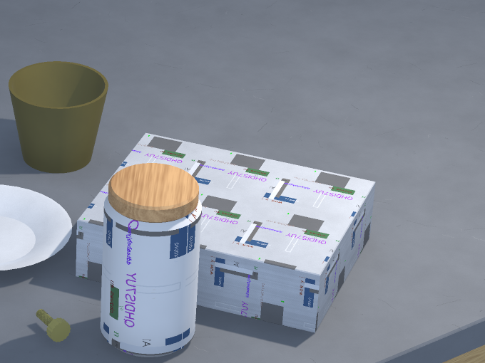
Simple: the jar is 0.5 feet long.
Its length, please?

0.5 feet

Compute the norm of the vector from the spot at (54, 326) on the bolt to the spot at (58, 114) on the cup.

Around 0.8 feet

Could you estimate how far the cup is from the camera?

Around 6.8 feet

